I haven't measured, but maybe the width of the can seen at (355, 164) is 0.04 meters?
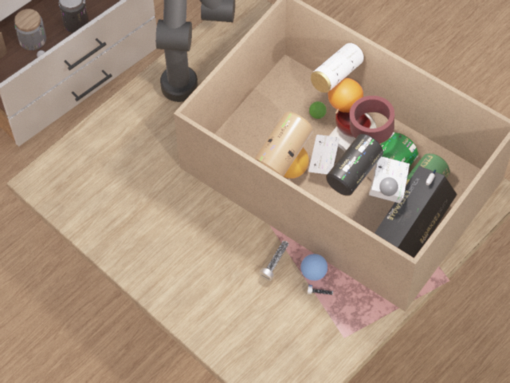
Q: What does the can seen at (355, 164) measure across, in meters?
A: 0.06 meters.
